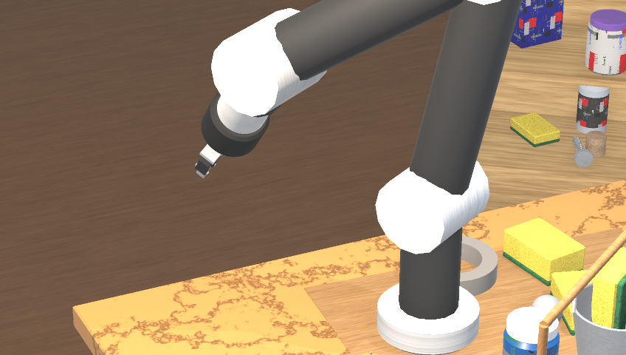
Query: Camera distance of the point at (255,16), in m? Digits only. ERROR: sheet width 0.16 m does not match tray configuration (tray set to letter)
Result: 5.37
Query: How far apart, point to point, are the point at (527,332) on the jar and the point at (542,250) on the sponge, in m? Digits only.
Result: 0.31
